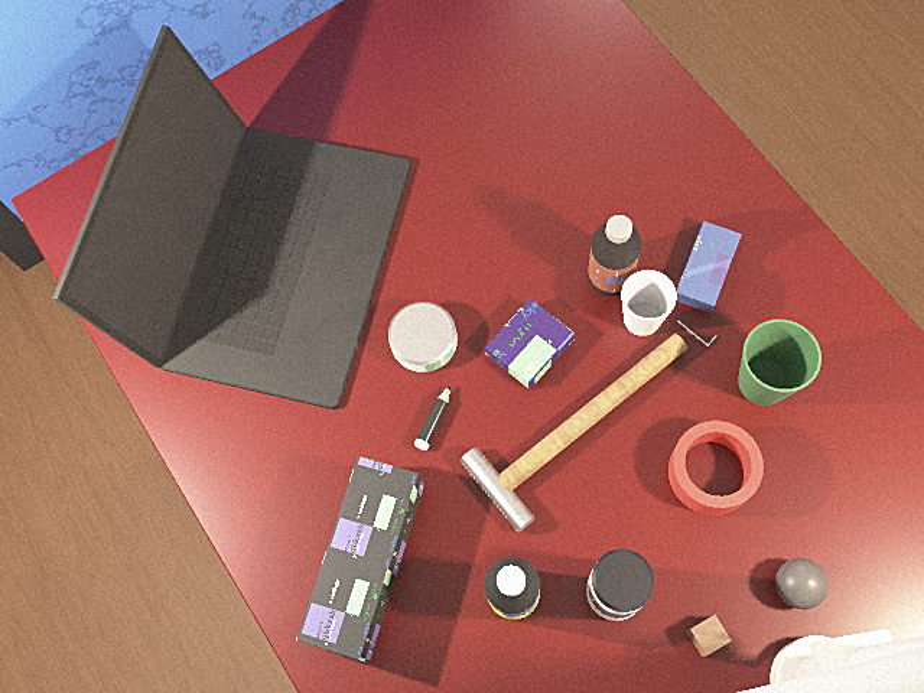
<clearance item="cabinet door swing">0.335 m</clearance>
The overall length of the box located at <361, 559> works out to 0.215 m.
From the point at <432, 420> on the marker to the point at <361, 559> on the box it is 0.196 m.
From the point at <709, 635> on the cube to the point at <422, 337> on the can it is 0.485 m.
